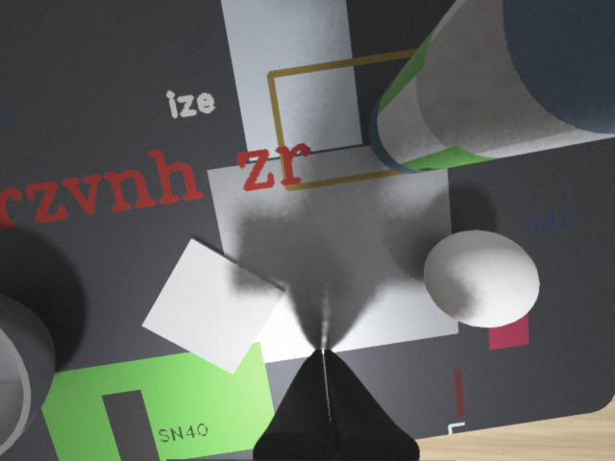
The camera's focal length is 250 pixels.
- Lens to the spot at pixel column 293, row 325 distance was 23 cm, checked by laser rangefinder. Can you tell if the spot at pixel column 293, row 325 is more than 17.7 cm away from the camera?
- Yes.
